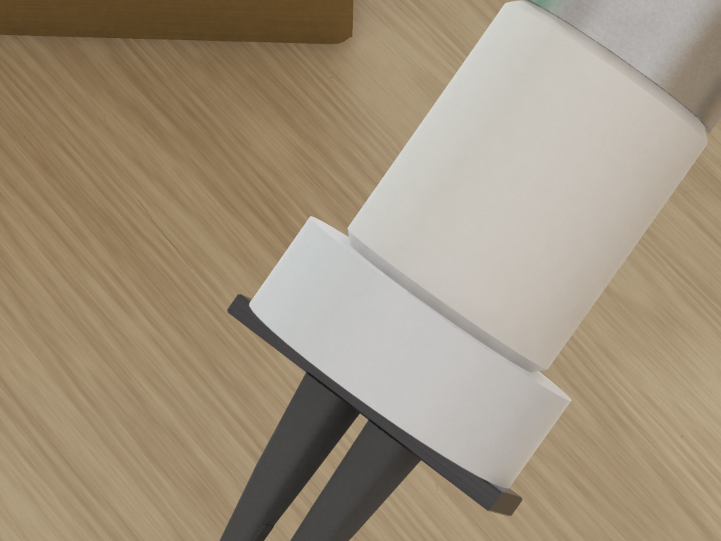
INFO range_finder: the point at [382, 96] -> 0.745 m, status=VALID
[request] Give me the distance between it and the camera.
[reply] 0.745 m.
